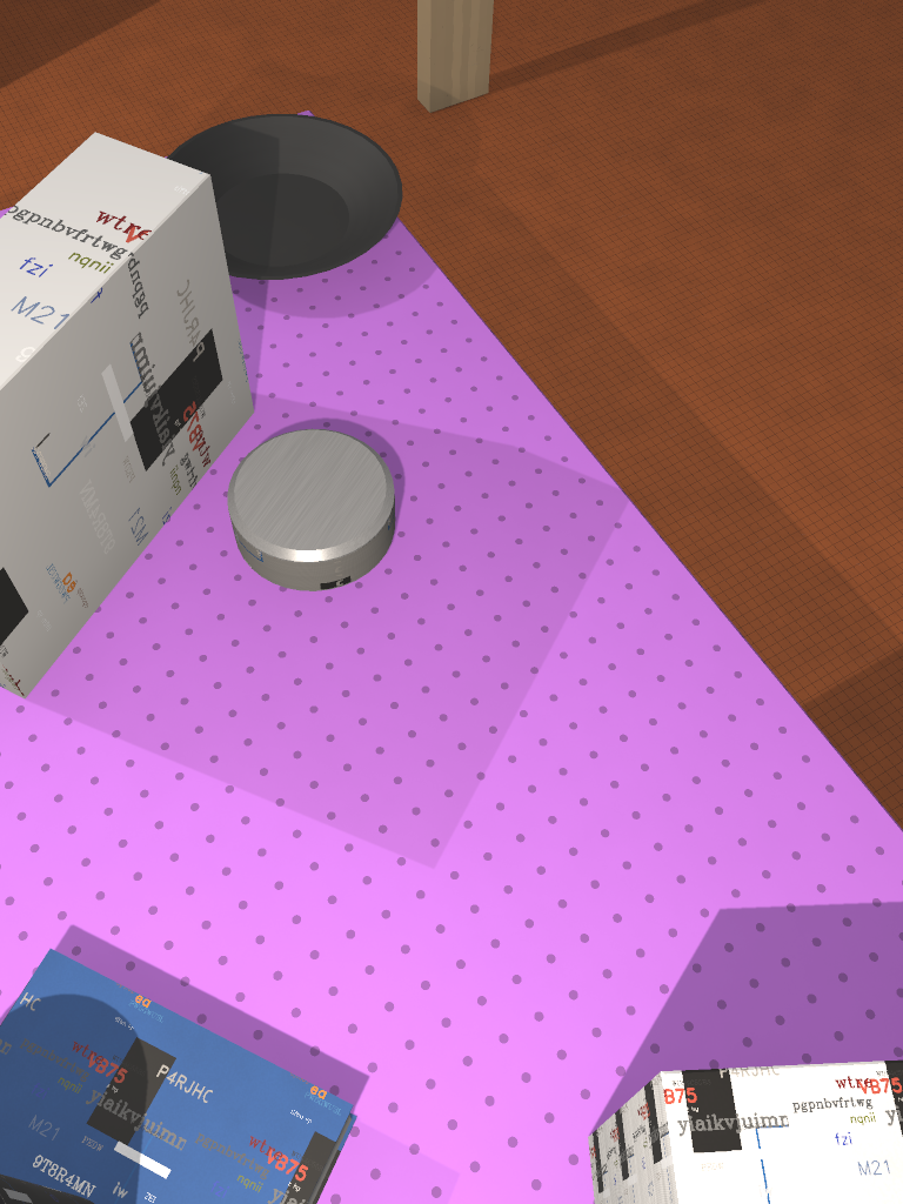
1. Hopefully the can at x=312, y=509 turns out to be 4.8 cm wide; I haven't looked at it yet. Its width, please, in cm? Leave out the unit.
8.3
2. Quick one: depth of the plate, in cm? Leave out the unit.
73.3
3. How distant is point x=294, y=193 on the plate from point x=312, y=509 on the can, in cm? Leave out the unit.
28.3
